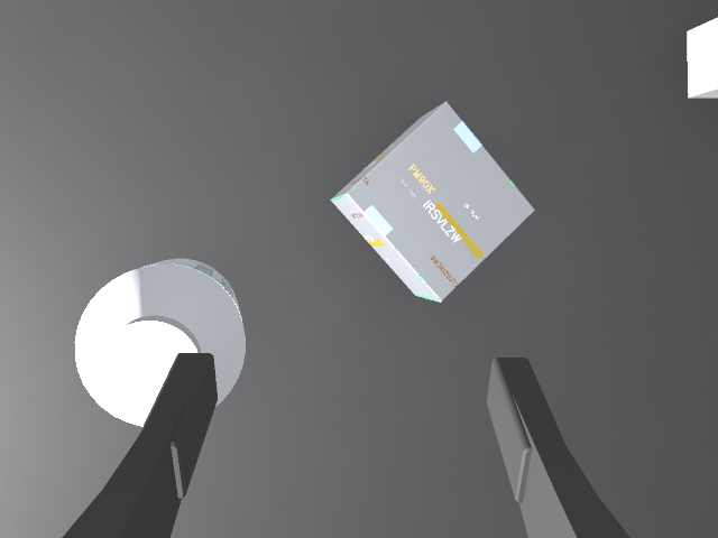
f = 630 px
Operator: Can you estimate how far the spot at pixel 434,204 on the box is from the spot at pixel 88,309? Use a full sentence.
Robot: Measured point to point, the spot at pixel 434,204 on the box and the spot at pixel 88,309 are 16.4cm apart.
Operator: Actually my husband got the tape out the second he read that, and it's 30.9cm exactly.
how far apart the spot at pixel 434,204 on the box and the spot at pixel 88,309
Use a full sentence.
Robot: A straight line from the spot at pixel 434,204 on the box to the spot at pixel 88,309 would be 30.9cm long.
